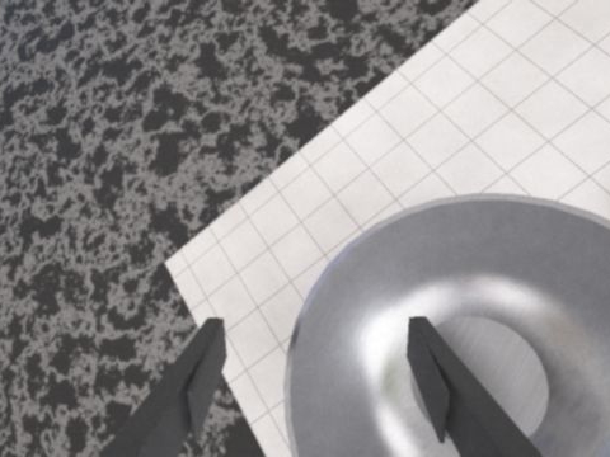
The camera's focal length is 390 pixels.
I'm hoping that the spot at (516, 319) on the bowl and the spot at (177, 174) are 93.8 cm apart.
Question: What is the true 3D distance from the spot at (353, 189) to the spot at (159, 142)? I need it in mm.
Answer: 1271

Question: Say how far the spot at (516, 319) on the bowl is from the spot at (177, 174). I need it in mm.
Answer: 1254

